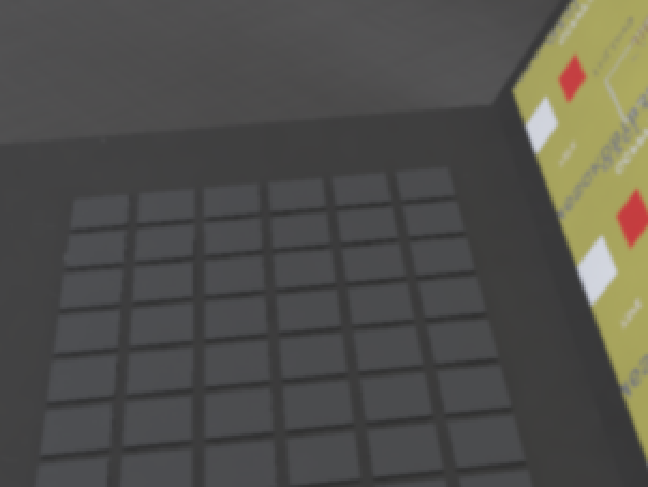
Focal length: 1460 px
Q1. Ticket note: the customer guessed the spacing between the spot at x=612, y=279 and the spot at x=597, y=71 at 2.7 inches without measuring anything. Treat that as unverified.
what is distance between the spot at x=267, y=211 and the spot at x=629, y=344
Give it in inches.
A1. 5 inches.

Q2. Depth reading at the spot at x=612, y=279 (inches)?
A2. 14.2 inches.

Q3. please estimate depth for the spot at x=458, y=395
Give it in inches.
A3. 13.9 inches.

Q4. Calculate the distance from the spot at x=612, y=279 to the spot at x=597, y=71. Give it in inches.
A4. 3 inches.

